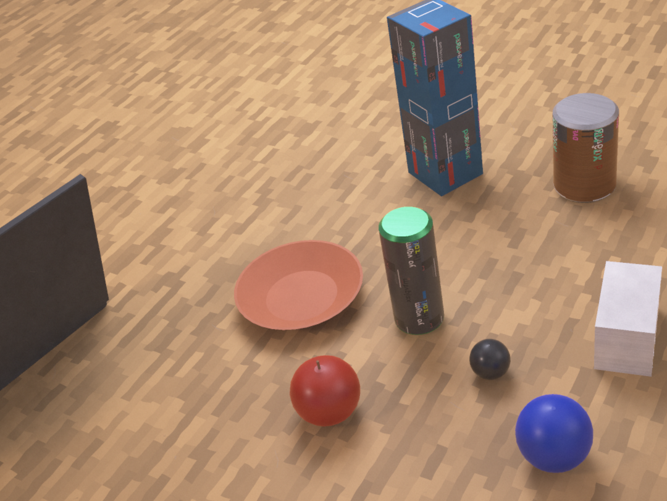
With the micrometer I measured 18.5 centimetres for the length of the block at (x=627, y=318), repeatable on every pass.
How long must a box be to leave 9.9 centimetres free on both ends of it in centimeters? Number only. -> 38.3
